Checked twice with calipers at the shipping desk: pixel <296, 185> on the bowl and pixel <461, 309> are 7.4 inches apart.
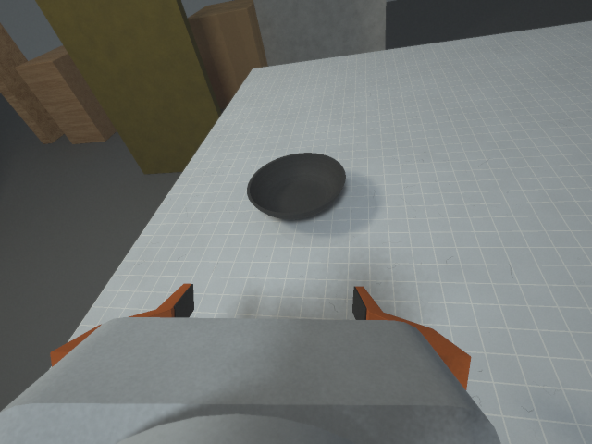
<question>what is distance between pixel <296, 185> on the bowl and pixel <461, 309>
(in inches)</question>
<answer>7.4 inches</answer>
